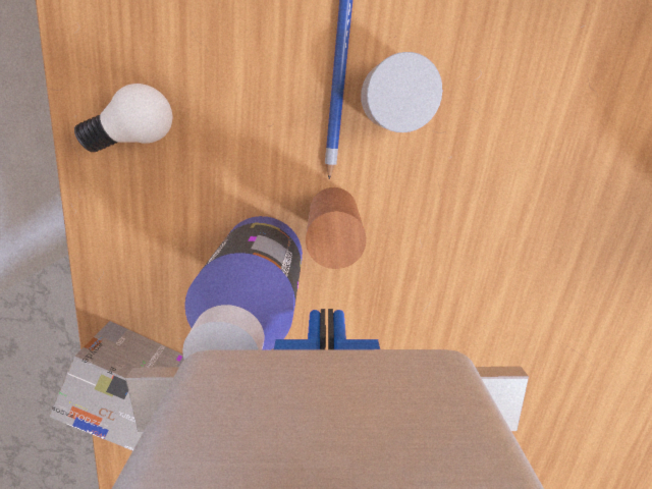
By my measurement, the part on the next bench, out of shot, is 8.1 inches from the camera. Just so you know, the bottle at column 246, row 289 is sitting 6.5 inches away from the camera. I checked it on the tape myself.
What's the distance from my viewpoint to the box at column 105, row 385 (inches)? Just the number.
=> 9.4
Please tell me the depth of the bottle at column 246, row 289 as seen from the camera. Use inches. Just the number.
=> 6.5
